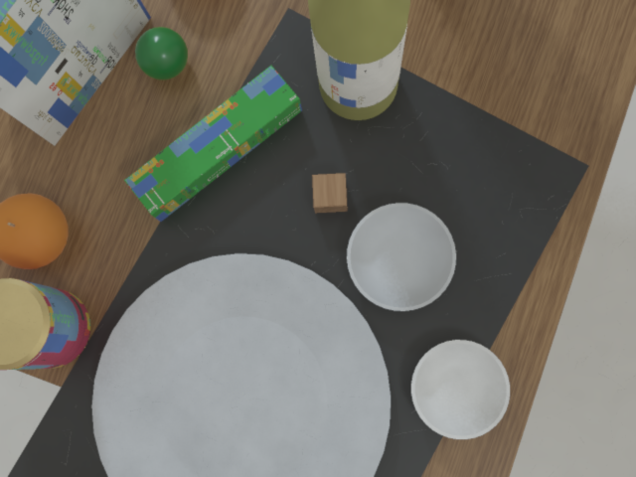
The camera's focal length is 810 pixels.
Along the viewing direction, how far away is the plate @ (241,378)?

74 cm

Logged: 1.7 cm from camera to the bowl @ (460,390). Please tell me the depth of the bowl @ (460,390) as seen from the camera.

I think there's been a mix-up: it looks like 73 cm, not 1.7 cm.

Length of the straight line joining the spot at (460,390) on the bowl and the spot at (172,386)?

26 cm

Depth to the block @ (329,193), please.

74 cm

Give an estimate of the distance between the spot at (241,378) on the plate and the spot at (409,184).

24 cm

